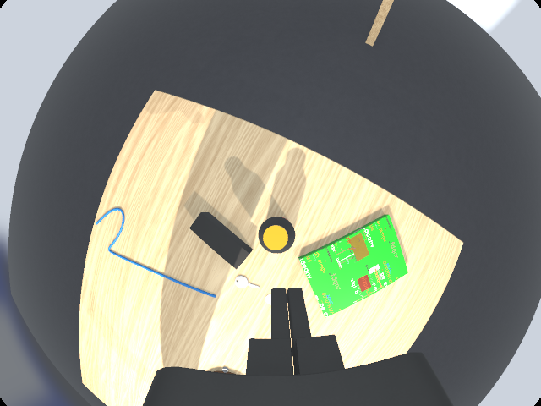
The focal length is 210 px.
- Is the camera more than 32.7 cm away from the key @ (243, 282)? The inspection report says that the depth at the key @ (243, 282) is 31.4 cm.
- No
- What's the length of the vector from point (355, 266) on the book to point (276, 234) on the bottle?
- 15.6 cm
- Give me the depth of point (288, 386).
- 4.4 cm
